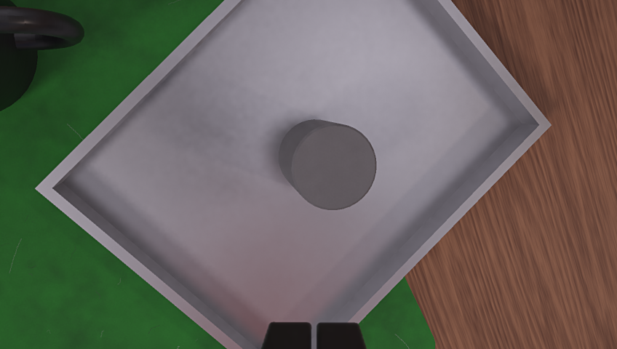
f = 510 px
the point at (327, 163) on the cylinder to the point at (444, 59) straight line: 117 millimetres
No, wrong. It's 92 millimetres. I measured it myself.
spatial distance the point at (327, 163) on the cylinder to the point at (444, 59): 92 millimetres
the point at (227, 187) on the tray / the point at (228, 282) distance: 47 millimetres
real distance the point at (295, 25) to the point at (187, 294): 135 millimetres
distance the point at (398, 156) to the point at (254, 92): 78 millimetres
